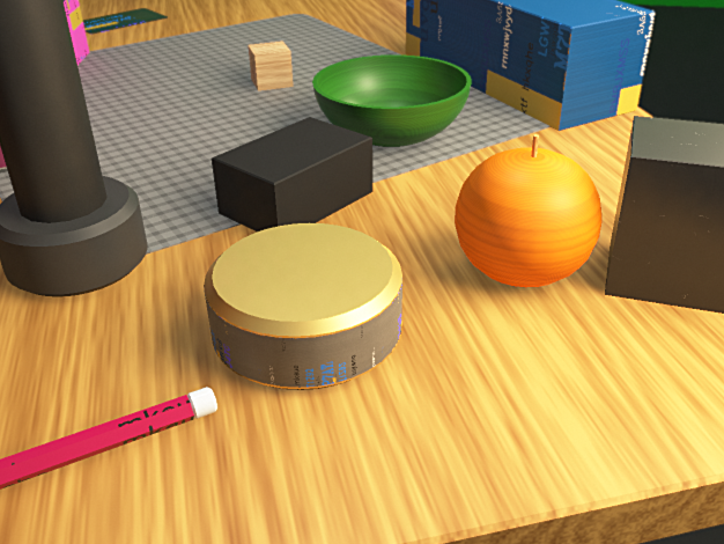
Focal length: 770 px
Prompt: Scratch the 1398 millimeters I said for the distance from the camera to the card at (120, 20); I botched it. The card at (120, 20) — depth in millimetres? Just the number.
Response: 794

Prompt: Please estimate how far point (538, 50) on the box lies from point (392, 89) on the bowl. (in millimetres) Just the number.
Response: 106

